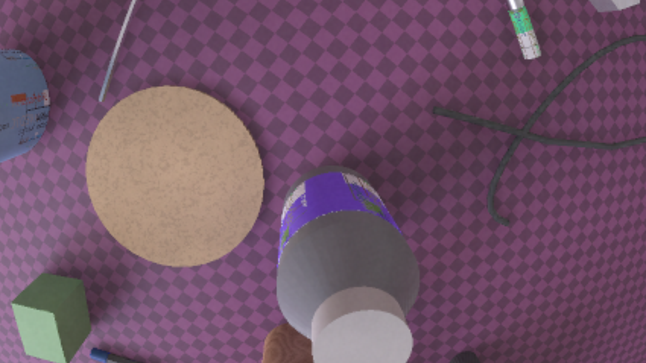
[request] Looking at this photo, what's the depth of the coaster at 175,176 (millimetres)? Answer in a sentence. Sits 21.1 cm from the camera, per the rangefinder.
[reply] It's 211mm away.
